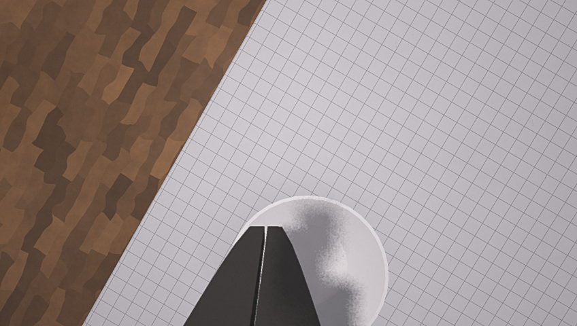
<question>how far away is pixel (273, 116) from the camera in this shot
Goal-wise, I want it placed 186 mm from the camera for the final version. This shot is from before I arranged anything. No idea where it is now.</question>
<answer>236 mm</answer>
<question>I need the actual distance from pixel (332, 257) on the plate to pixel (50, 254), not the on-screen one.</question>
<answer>1222 mm</answer>
